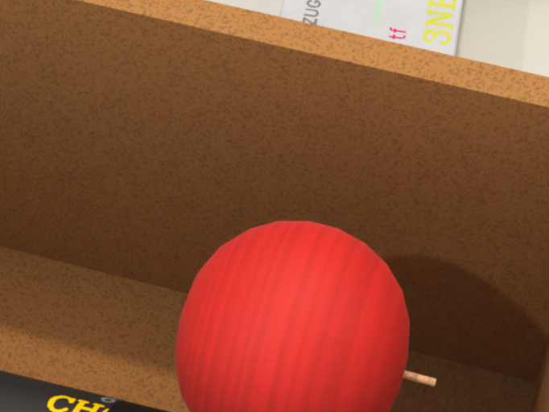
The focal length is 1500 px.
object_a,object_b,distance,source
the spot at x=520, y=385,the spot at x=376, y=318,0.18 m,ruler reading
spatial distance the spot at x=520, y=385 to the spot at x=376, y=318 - 0.18 m
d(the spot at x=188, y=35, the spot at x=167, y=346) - 0.159 m
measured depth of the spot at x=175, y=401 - 0.586 m
